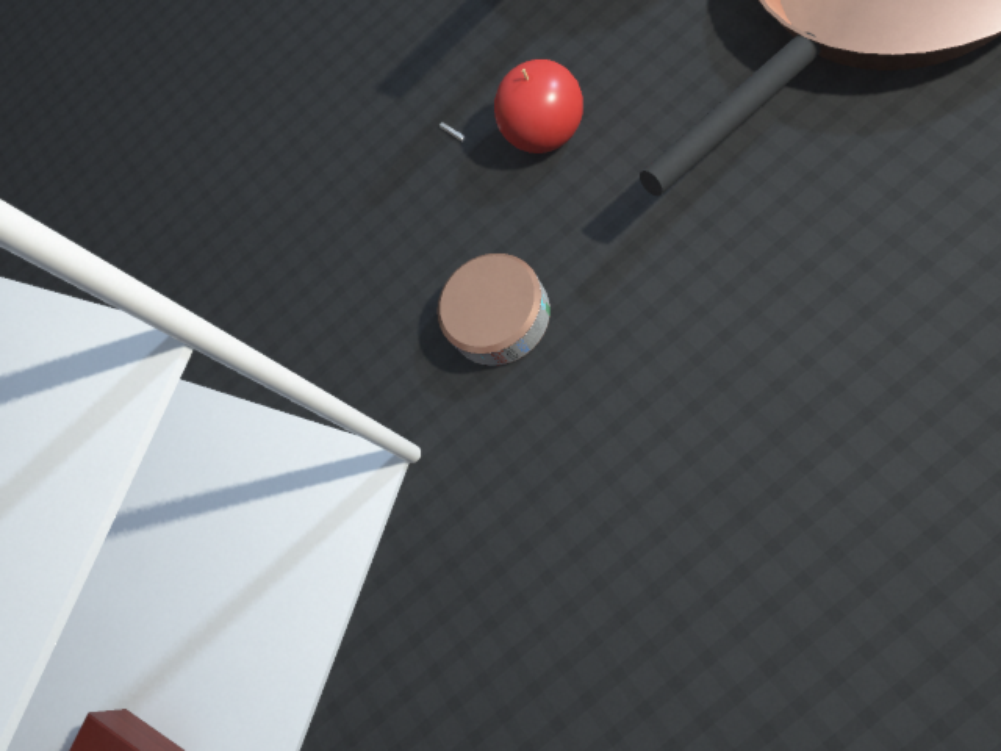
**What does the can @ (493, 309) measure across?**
82 mm

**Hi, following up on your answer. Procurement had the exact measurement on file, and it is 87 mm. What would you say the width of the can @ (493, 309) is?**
87 mm

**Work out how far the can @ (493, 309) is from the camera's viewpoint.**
597 mm

